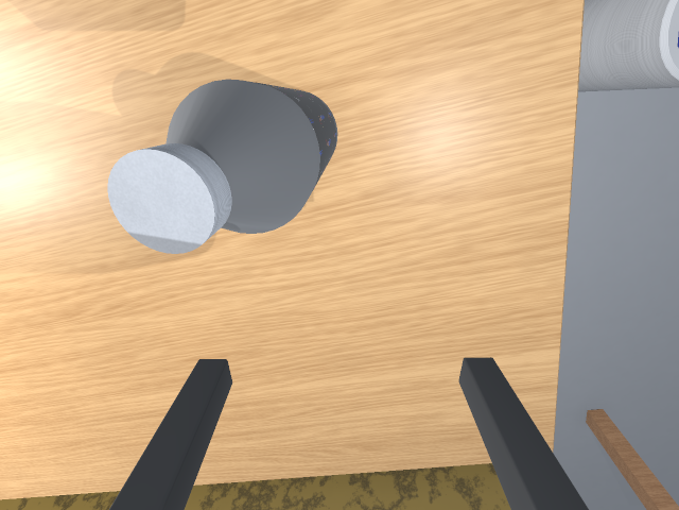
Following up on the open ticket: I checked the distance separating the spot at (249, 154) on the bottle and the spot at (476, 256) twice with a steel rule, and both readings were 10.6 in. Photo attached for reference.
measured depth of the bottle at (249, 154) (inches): 4.5
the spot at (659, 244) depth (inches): 41
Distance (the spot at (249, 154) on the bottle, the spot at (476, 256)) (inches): 10.6
